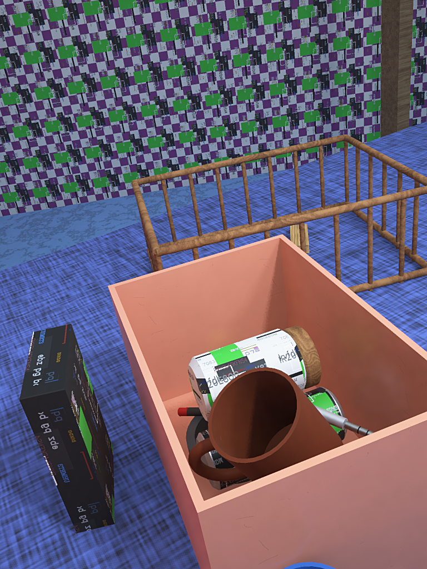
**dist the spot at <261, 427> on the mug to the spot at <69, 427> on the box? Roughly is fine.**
6 in

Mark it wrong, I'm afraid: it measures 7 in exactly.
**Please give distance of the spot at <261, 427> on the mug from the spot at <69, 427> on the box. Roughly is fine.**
7 in

